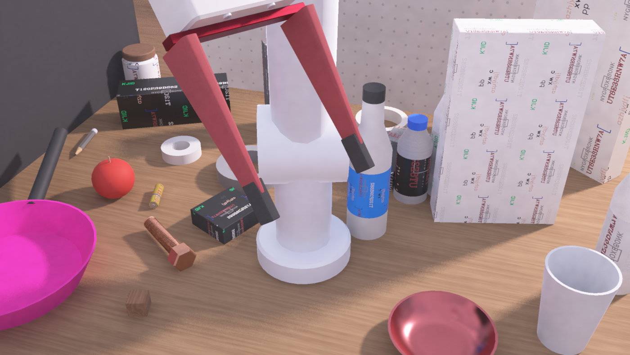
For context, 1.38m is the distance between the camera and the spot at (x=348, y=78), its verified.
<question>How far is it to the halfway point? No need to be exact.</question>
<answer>0.69m</answer>
